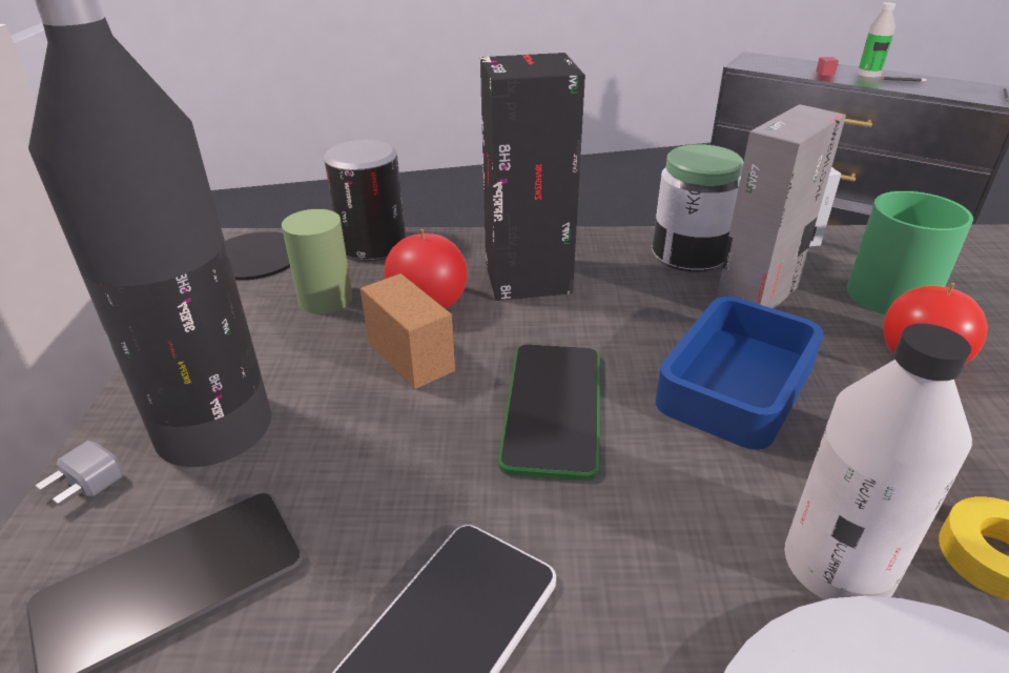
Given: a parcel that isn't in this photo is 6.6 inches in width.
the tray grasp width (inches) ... 3.8
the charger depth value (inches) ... 18.8
